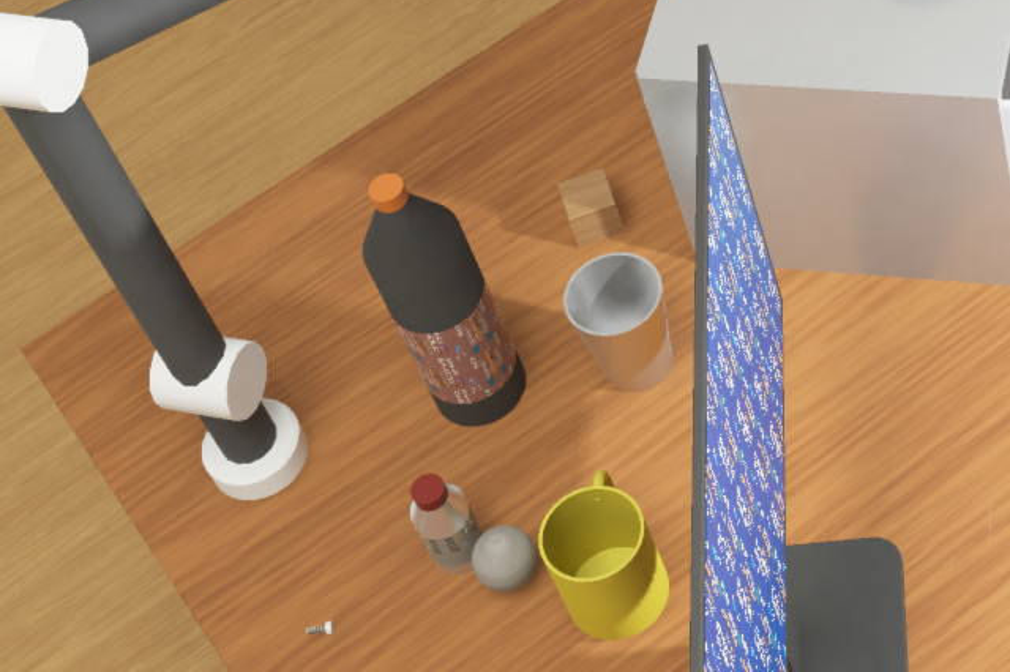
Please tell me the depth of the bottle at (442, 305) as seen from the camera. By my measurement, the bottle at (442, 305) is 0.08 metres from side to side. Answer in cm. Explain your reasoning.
Real span = 8.0 cm, as given
Opposite edges: (393, 320), (482, 276)
Apparent span = sqrt((482 - 393)^2 + (320 - 276)^2) = 99 px
Focal length ≈ 2510 px
Distance from the camera = focal length * real span / apparent span = 2510 * 8.0 / 99 = 202.8 cm
